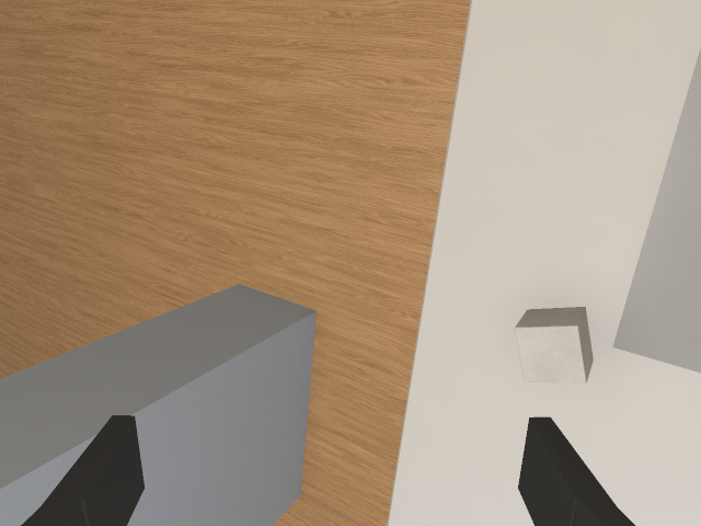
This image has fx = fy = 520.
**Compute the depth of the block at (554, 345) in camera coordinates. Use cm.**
Approximately 34 cm.

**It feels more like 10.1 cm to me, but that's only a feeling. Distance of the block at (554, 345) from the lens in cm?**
Approximately 34 cm.

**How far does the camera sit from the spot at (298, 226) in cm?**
Approximately 128.4 cm.

